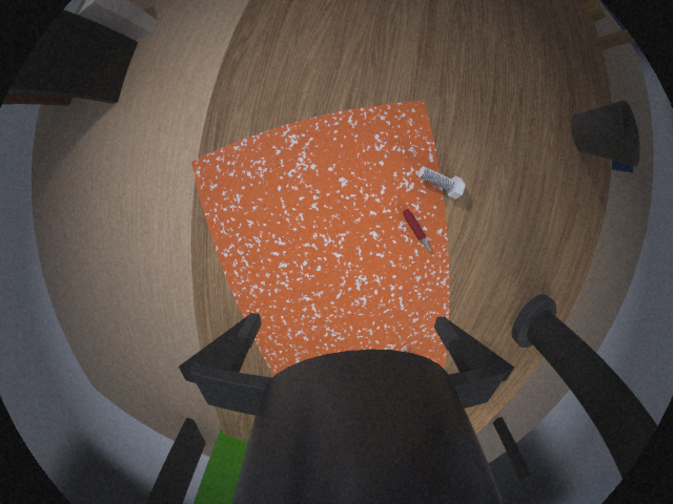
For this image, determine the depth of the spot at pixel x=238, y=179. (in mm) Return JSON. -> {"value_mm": 203}
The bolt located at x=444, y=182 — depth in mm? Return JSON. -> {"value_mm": 188}
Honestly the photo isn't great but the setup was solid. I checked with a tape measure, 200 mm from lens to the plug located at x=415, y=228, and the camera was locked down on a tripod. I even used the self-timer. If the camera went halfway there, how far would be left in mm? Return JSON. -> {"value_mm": 100}
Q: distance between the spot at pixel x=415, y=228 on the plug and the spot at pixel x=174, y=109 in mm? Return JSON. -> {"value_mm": 1415}
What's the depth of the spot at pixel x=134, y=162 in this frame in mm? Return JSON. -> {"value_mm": 946}
